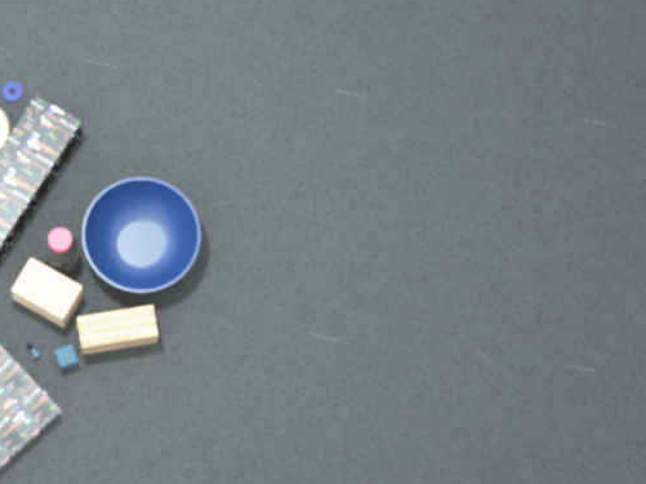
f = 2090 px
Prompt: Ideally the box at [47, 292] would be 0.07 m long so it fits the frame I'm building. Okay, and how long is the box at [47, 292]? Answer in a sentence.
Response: It measures roughly 0.08 m.

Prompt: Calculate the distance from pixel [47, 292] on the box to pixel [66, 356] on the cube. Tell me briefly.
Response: About 0.09 m apart.

